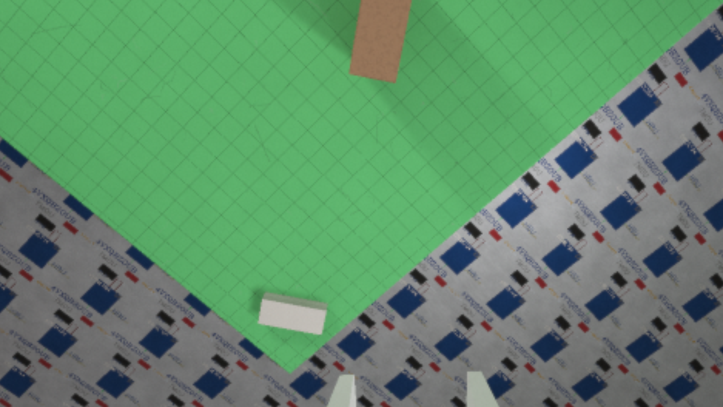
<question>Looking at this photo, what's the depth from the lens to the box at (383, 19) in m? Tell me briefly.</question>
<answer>It's roughly 0.337 meters from the lens.</answer>
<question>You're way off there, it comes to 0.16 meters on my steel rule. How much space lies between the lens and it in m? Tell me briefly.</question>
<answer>According to the information above, 0.16 meters.</answer>
